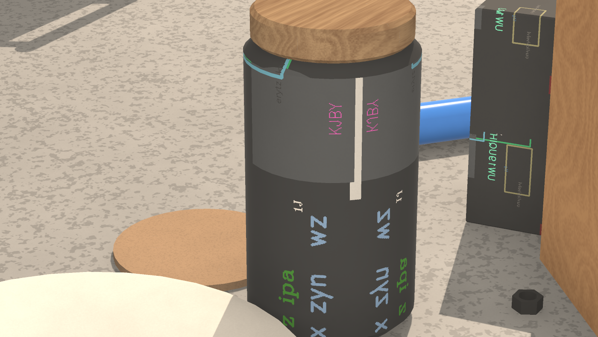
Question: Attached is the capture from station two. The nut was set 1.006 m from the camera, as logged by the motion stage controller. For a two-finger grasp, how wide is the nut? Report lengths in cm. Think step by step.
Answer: Distance ≈ 100.6 cm (given)
Endpoints: (511, 302), (543, 302)
Span in pixels = 543 − 511 = 32 px
Focal length ≈ 1590 px
Real span = distance × span in pixels / focal length = 100.6 × 32 / 1590 = 2.0 cm
